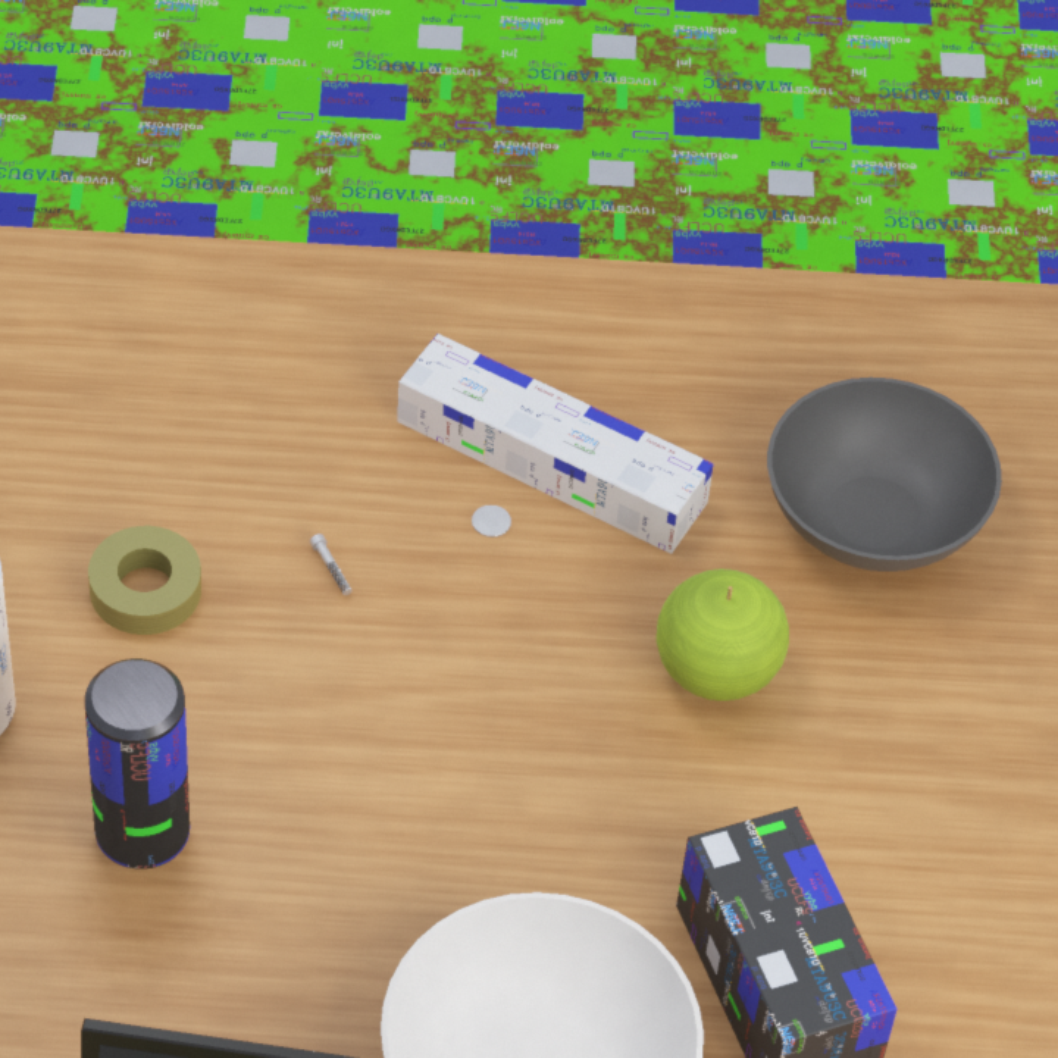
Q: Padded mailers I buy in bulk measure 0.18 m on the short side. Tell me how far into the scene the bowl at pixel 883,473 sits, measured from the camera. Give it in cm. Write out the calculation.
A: True size ≈ 13.5 cm
Edges: (769, 474), (999, 474)
Apparent size = 999 − 769 = 230 px
Focal length ≈ 3510 px
Distance from the camera = focal length × true size ÷ apparent size = 3510 × 13.5 ÷ 230 = 206.0 cm
